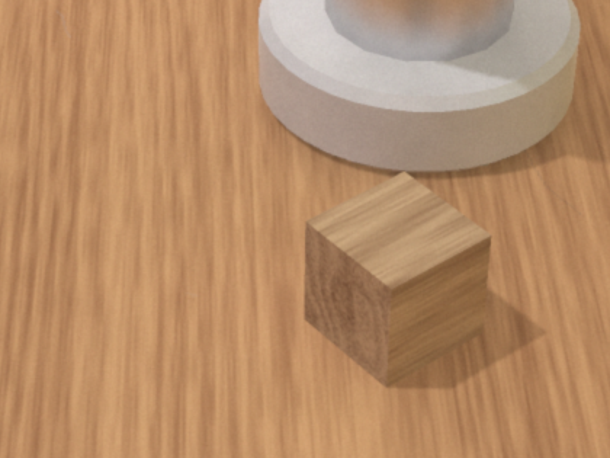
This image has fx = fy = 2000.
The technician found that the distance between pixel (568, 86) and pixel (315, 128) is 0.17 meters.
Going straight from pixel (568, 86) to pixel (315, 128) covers 0.17 meters.
